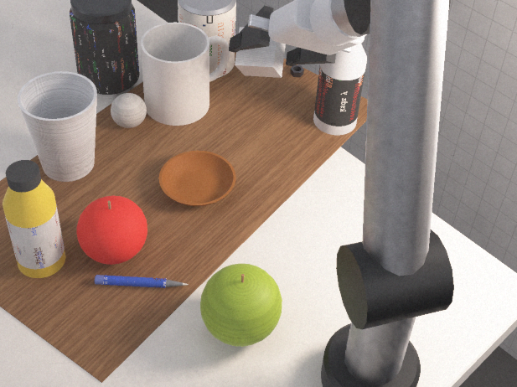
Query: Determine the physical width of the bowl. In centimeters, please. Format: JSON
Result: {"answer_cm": 8.6}
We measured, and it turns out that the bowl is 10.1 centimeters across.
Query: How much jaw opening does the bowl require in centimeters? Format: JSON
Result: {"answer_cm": 10.1}
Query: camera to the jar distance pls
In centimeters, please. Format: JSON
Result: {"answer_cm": 114.4}
